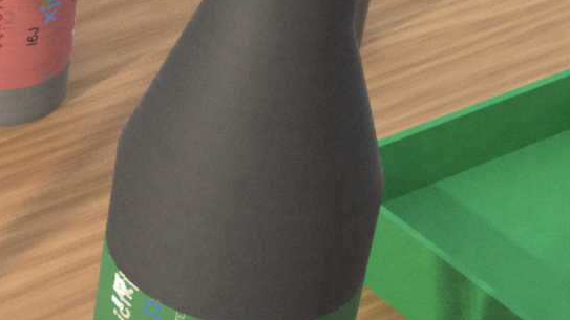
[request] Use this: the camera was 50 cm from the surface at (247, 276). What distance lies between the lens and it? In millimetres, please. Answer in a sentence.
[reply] Seen from the camera, the surface at (247, 276) lies at a depth of 500 mm.
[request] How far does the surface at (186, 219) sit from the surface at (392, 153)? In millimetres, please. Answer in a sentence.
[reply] The direct distance between the surface at (392, 153) and the surface at (186, 219) works out to 258 mm.
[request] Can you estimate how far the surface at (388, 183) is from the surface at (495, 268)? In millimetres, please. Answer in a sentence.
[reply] As the crow flies, the surface at (495, 268) to the surface at (388, 183) is 46 mm.
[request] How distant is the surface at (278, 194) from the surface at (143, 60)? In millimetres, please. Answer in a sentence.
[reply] The Euclidean distance from the surface at (143, 60) to the surface at (278, 194) measures 330 mm.
